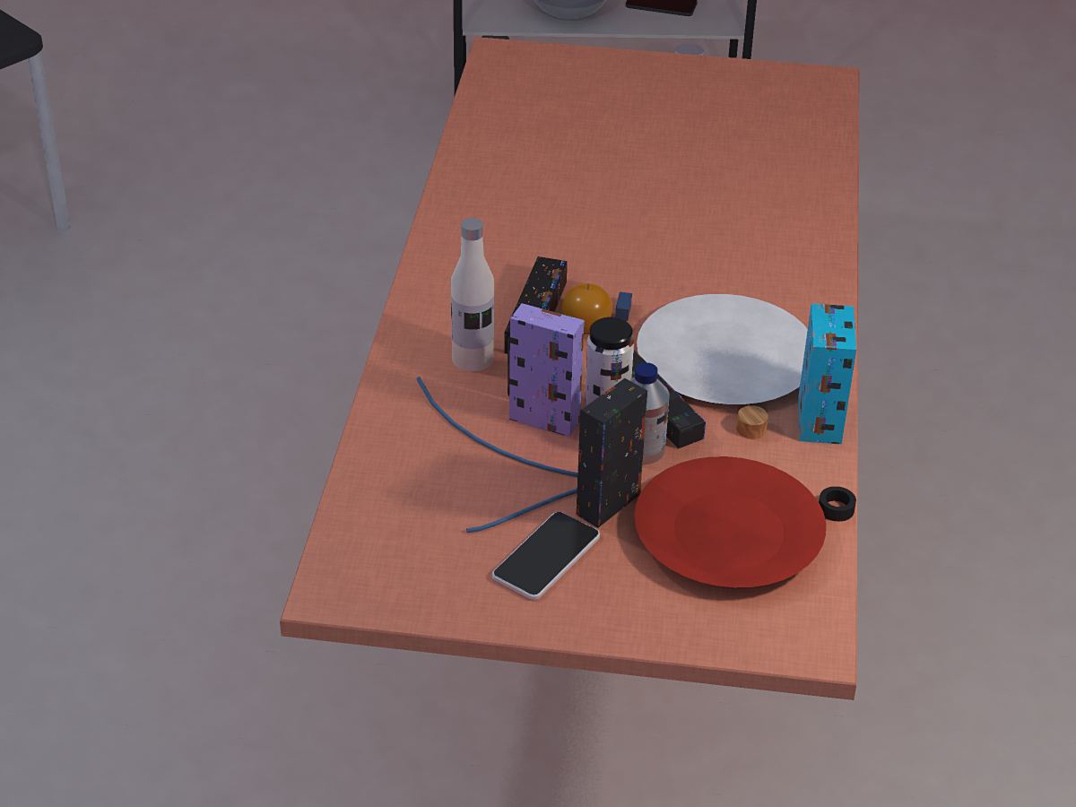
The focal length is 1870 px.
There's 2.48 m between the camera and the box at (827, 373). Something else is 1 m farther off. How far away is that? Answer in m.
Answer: 3.48
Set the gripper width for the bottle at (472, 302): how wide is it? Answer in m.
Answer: 0.06
